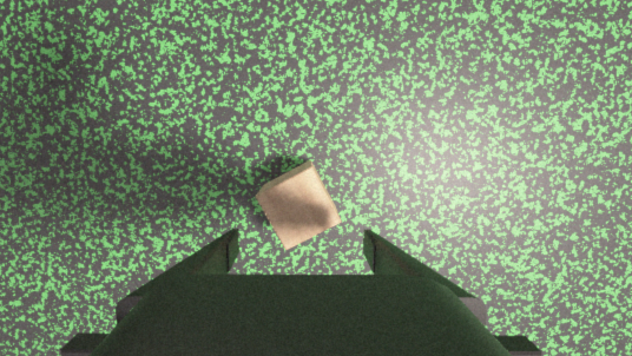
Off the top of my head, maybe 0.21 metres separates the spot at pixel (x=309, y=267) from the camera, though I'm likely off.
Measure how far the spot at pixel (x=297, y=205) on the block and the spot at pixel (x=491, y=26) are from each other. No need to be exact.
Approximately 0.17 metres
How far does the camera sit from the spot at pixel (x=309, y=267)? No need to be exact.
Approximately 0.22 metres
